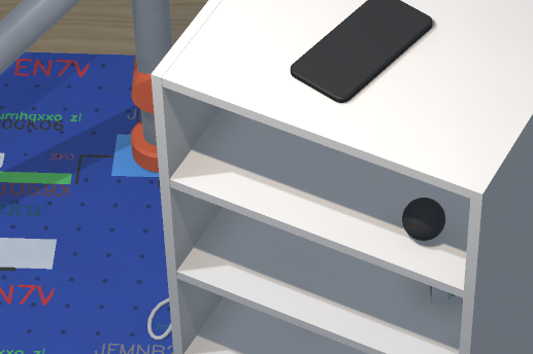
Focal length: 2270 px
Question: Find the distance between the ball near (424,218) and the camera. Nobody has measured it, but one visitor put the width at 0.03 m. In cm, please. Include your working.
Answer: True size ≈ 4.1 cm
Opposite edges: (402, 219), (444, 219)
Size in the image = 444 − 402 = 42 px
Depth = focal length × true size ÷ size in the image = 2270 × 4.1 ÷ 42 = 221.6 cm
